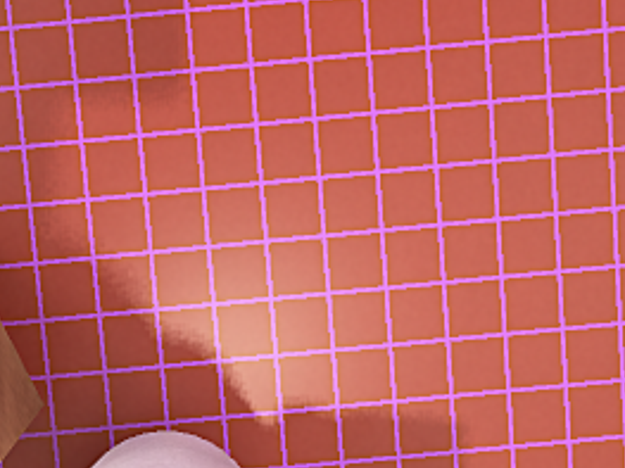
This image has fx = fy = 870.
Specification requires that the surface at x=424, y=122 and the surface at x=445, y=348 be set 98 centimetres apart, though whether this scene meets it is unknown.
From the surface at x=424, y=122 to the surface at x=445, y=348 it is 5.5 centimetres.
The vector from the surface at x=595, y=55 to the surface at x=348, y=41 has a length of 5.9 centimetres.
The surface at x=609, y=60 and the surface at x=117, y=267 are 12.7 centimetres apart.
